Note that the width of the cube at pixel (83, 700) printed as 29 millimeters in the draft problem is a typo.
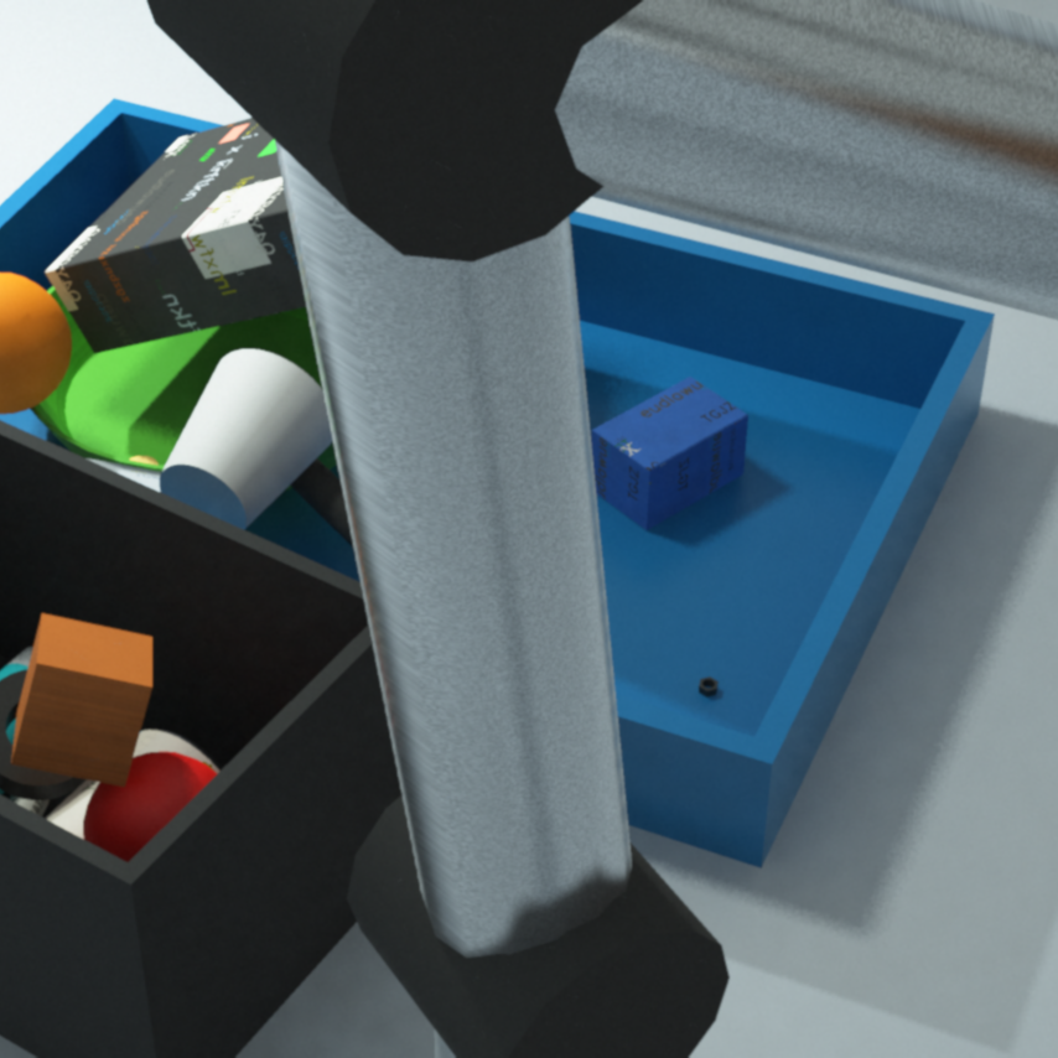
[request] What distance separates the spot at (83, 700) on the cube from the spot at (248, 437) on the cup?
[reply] 280 millimeters
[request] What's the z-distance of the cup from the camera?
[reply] 1330 millimeters
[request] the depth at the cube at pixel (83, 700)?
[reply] 1082 millimeters
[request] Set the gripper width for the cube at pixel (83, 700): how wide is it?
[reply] 53 millimeters
